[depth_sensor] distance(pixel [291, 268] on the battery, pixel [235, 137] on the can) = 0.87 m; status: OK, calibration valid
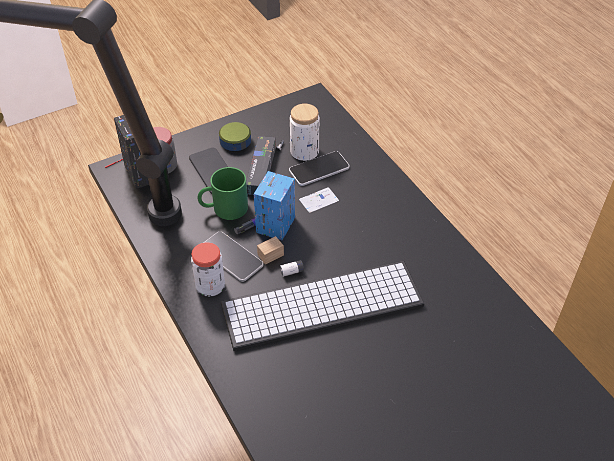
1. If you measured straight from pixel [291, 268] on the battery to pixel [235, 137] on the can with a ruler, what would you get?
0.87 m
